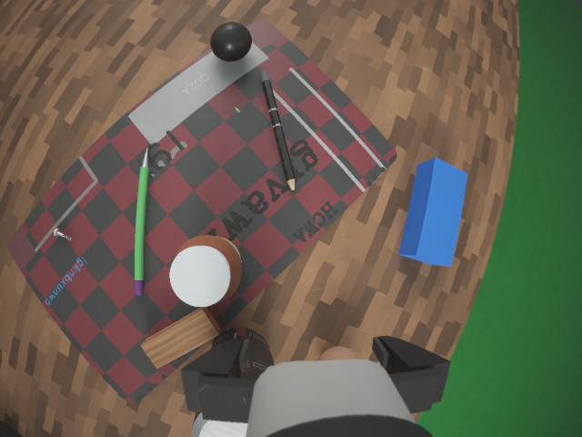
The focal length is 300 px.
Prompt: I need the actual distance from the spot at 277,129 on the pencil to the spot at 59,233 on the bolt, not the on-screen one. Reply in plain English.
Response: The straight-line distance between the spot at 277,129 on the pencil and the spot at 59,233 on the bolt is 8.9 in.

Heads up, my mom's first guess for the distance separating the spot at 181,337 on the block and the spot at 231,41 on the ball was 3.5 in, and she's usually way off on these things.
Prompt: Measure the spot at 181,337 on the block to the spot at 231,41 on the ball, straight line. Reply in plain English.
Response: In the real scene, the spot at 181,337 on the block and the spot at 231,41 on the ball are separated by 10.1 in, point to point.

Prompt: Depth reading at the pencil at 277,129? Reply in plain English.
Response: Measured from the camera, the pencil at 277,129 is 10.3 in away.

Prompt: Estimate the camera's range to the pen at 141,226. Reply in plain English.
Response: The pen at 141,226 has a depth from the camera of 9.2 in.

